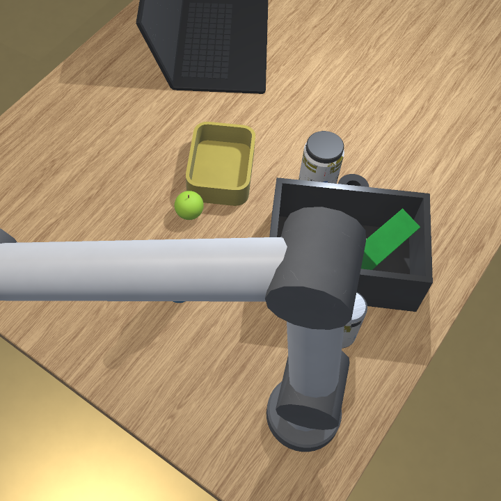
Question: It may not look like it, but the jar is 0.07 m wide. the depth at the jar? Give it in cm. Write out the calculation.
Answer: Actual size = 7.0 cm, as given
Endpoints: (303, 153), (342, 160)
Size in pixels = sqrt((342 - 303)^2 + (160 - 153)^2) = 40 px
Focal length ≈ 700 px
Distance from the camera = focal length * actual size / size in pixels = 700 * 7.0 / 40 = 122.5 cm
